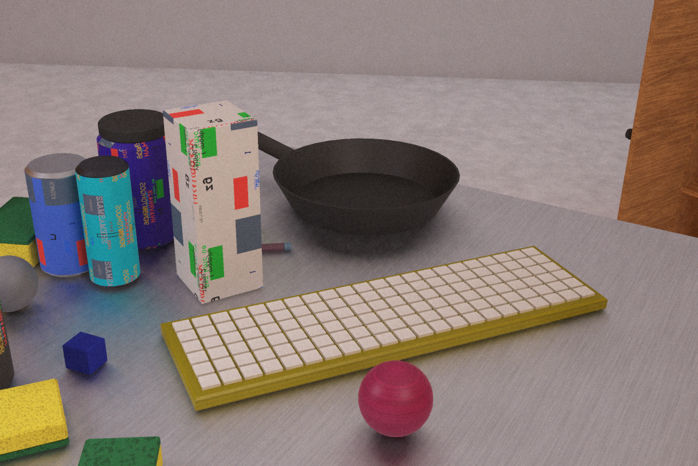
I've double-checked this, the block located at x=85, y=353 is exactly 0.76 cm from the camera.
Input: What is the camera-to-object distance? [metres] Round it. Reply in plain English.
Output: About 0.76 metres, going by the photo. Is 0.76 cm a typo?
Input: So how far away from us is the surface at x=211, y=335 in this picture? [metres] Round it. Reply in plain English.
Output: Close to 0.8 metres.
